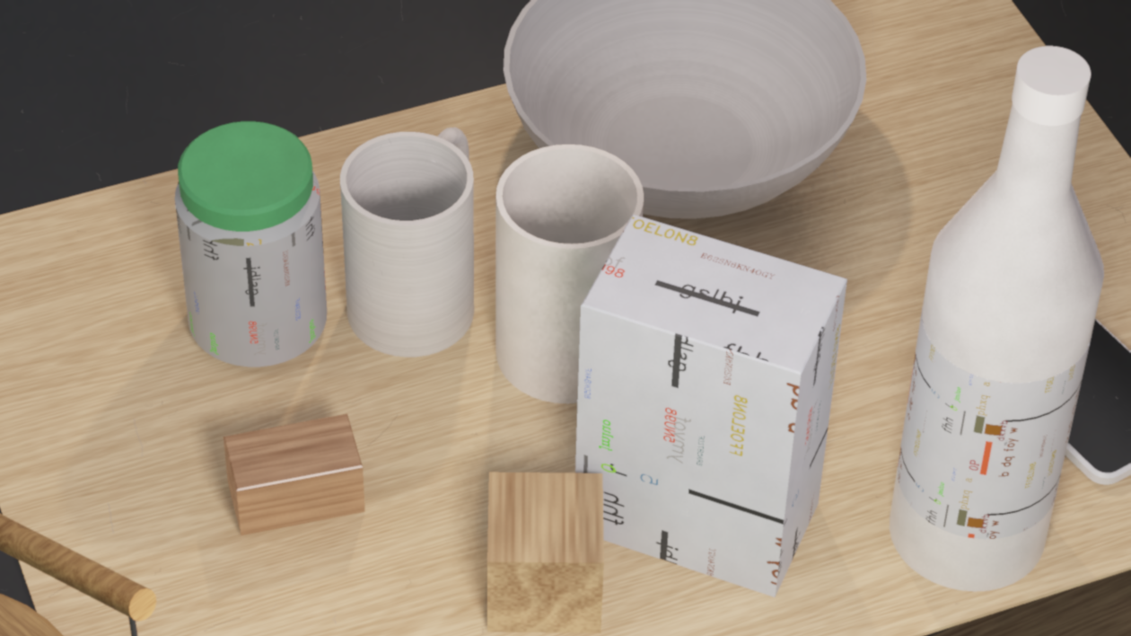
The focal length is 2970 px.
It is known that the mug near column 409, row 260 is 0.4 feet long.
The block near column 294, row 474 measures 0.2 feet across.
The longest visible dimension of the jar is 0.4 feet.
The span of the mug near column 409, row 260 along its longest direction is 0.4 feet.
